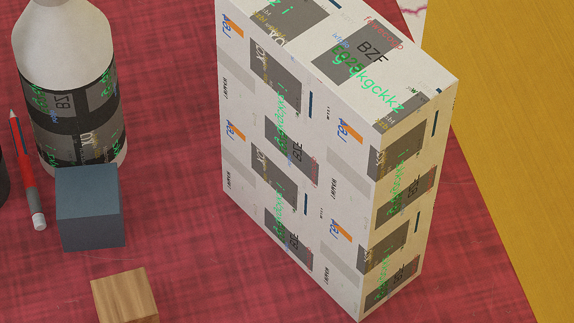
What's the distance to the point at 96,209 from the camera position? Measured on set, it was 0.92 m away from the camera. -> 0.92 m
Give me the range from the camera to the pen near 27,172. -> 0.983 m
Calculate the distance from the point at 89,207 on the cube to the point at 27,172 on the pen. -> 0.089 m
